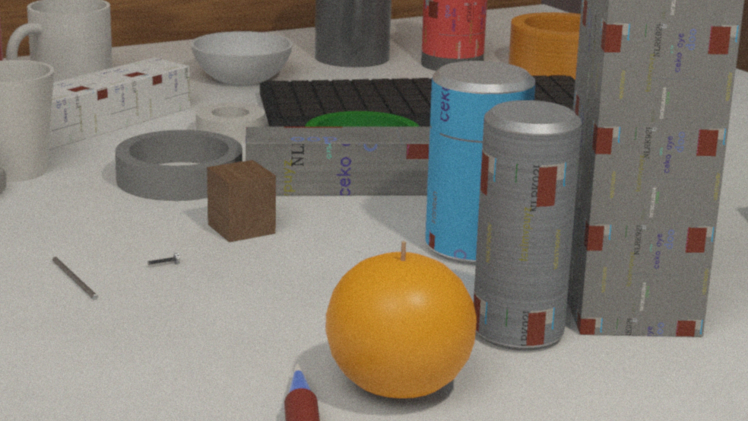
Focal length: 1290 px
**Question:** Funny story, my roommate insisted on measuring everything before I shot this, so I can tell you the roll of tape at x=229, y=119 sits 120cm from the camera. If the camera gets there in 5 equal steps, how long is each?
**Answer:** 24cm

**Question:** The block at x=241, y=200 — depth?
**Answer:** 97cm

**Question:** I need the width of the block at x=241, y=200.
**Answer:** 5cm

